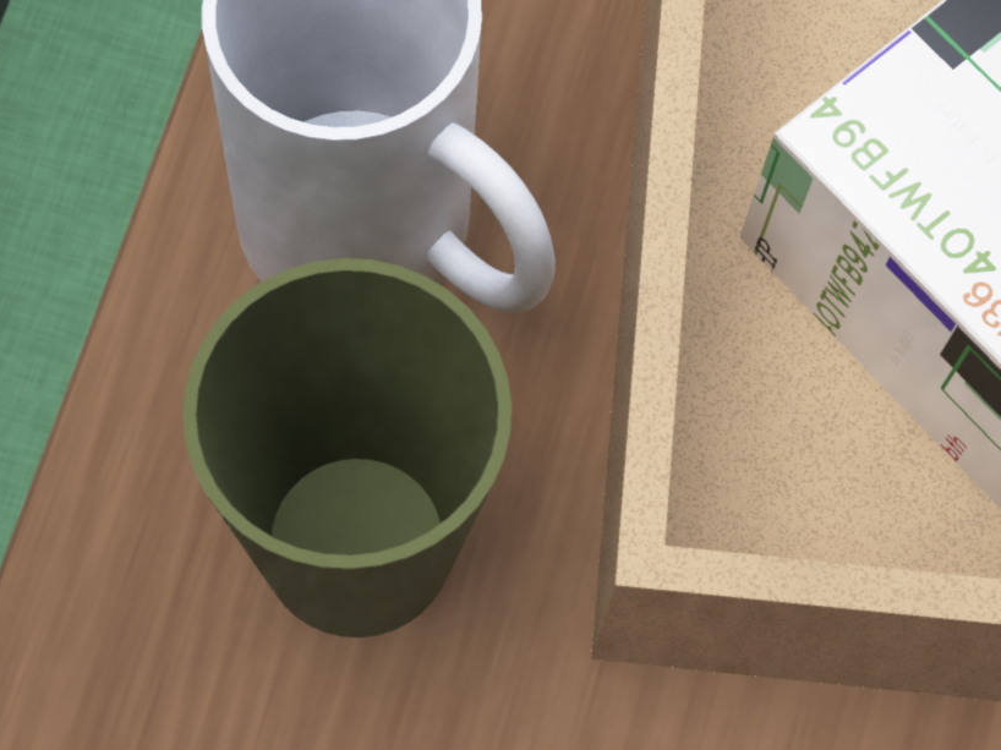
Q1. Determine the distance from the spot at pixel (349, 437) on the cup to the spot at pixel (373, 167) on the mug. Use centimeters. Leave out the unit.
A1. 8.9

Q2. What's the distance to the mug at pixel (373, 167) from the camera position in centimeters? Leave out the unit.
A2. 55

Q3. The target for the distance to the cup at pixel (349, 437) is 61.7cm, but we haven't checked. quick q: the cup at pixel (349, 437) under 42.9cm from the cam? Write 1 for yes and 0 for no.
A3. 0

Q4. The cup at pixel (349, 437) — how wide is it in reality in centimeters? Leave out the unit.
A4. 7.3

